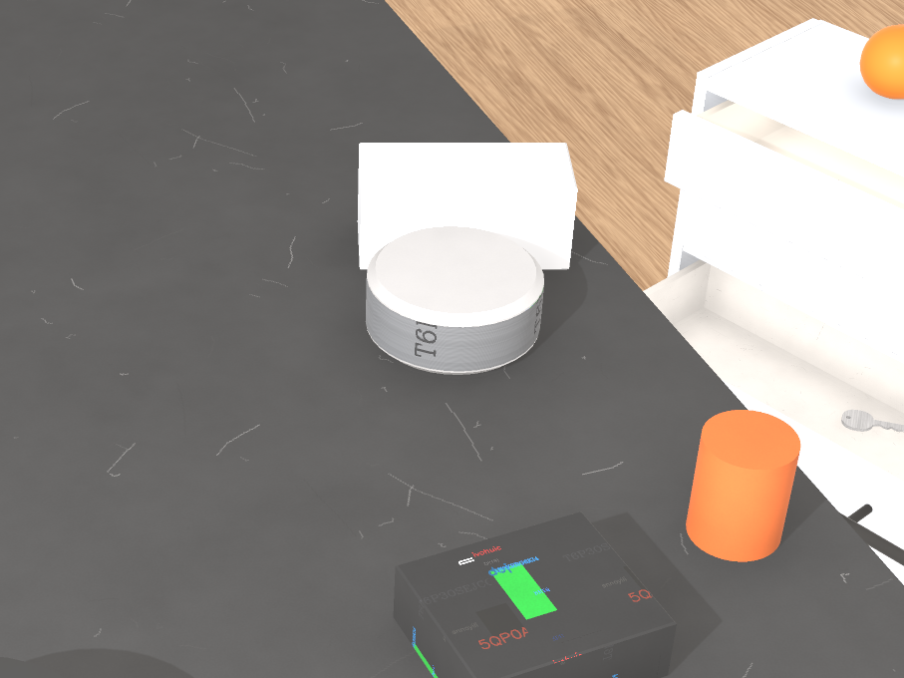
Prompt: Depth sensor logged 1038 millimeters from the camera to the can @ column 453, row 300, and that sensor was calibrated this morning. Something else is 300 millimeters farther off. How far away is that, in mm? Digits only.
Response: 1338

